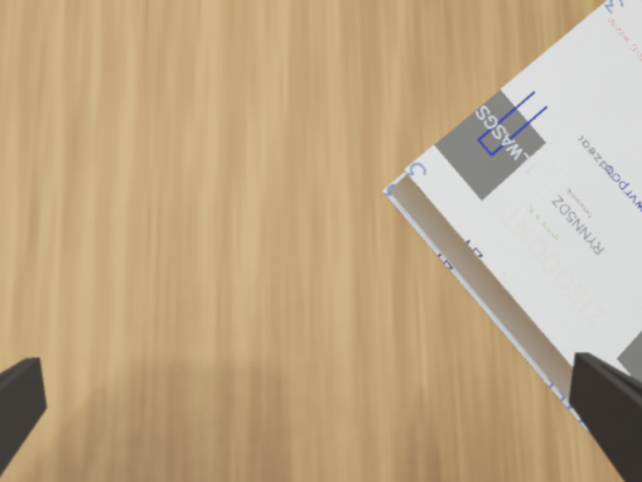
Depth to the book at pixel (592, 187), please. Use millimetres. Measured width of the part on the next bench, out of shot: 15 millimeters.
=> The distance from the camera to the book at pixel (592, 187) is 220 millimeters.
